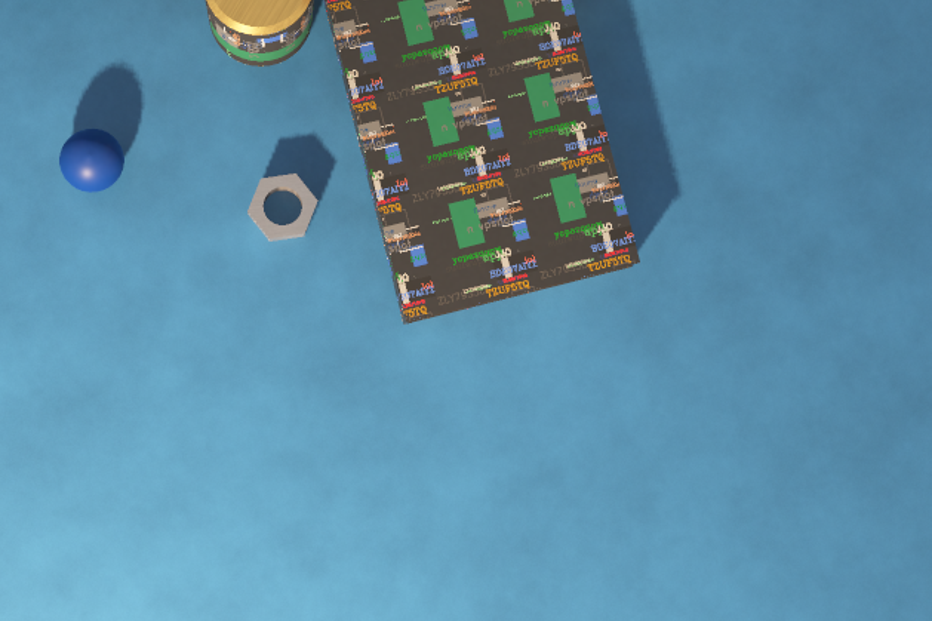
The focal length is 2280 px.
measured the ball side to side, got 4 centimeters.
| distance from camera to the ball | 148 centimeters |
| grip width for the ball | 4 centimeters |
